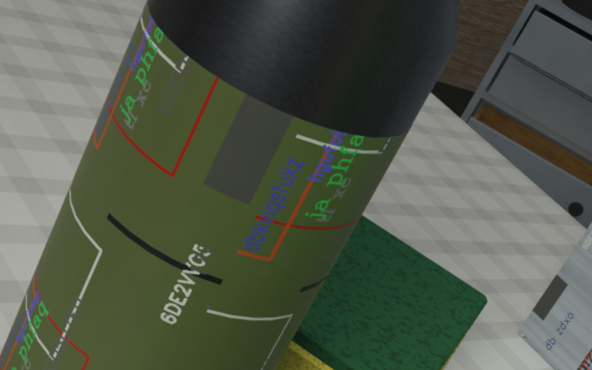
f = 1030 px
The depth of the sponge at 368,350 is 334 millimeters.
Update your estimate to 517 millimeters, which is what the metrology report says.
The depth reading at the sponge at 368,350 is 517 millimeters.
